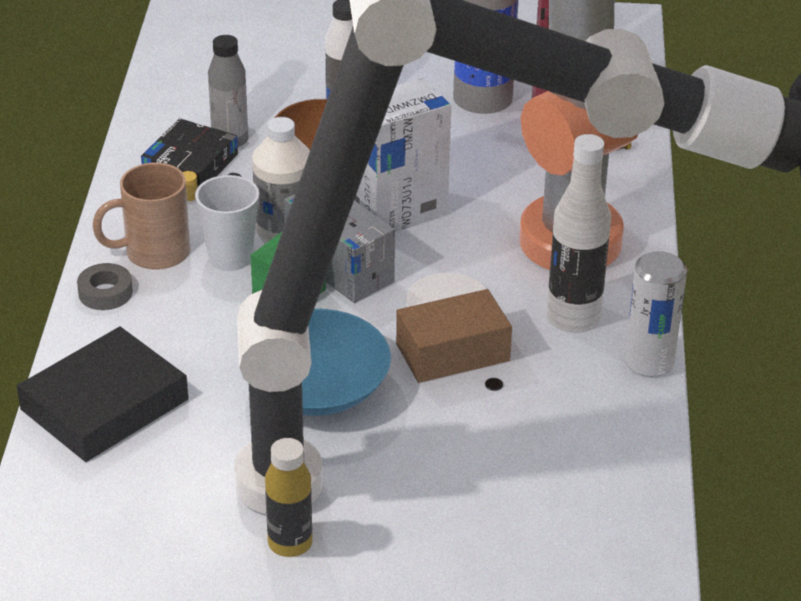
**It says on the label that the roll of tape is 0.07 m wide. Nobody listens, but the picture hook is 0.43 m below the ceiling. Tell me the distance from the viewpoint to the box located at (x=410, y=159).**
2.61 m

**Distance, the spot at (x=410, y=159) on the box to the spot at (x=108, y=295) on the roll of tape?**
0.44 m

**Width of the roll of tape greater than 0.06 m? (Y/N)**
Y

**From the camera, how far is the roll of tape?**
2.53 m

